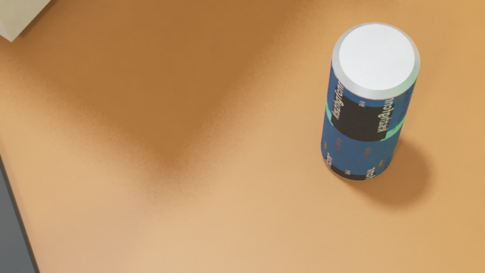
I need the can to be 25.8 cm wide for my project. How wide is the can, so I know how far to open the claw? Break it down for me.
Distance ≈ 58.3 cm
Endpoints: (327, 95), (408, 107)
Apparent span = sqrt((408 - 327)^2 + (107 - 95)^2) = 82 px
Focal length ≈ 930 px
True span = distance * apparent span / focal length = 58.3 * 82 / 930 = 5.1 cm
